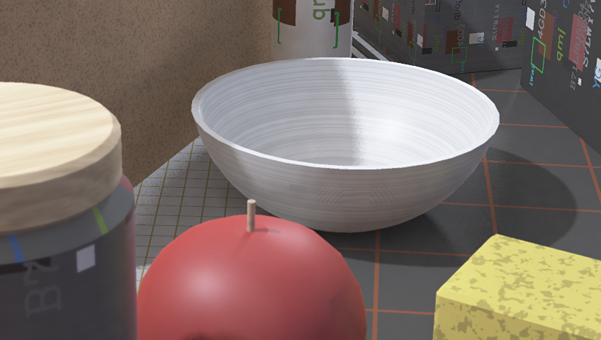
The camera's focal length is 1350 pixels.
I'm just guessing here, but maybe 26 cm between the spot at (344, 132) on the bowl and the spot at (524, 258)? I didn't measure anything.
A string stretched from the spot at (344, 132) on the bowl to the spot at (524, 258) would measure 17 cm.
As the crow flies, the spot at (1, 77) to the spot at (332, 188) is 14 cm.
